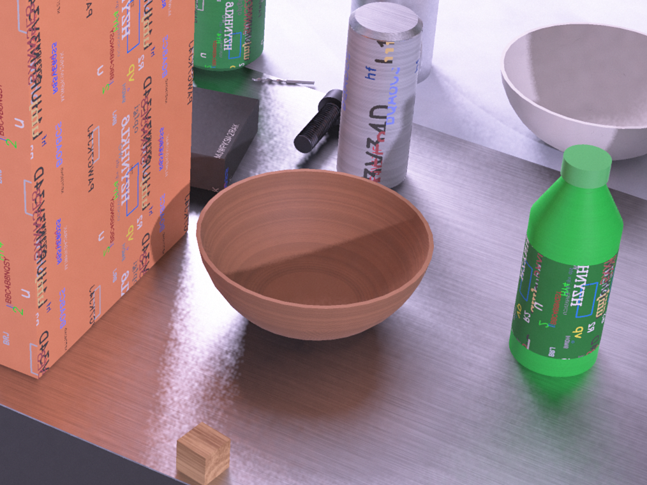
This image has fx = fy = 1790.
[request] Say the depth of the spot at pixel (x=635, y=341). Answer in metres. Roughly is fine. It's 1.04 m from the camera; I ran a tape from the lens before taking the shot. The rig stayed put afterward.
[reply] 1.04 m
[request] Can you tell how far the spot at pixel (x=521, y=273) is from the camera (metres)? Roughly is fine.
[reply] 1 m
